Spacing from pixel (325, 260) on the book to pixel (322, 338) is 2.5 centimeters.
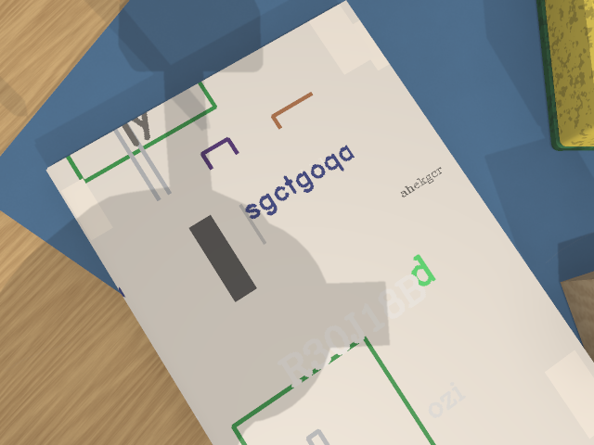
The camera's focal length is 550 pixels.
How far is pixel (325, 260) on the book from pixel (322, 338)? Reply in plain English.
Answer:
2.5 centimeters
